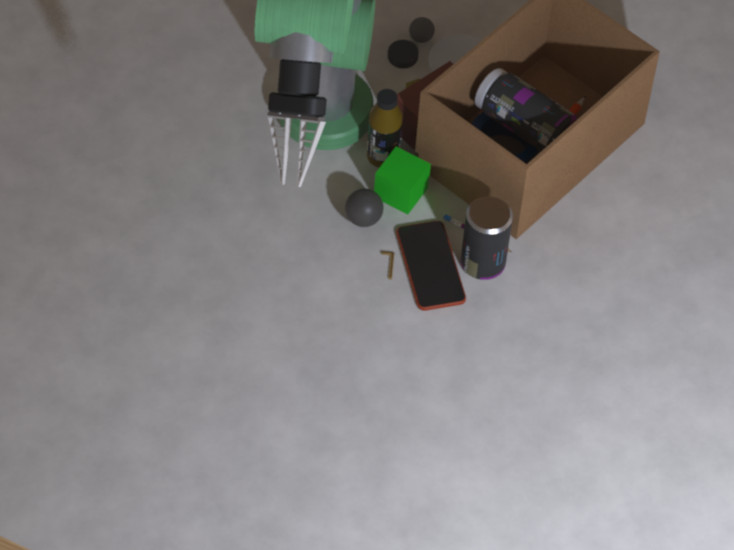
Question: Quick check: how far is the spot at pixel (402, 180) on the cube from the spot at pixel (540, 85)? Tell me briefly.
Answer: Approximately 0.32 m.

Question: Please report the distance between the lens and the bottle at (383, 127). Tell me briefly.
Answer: 3.68 m.

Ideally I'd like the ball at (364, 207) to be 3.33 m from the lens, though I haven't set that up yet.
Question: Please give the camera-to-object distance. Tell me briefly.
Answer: About 3.65 m from the camera.

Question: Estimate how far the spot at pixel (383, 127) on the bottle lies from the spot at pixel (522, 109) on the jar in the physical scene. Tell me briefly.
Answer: 0.2 m or so.

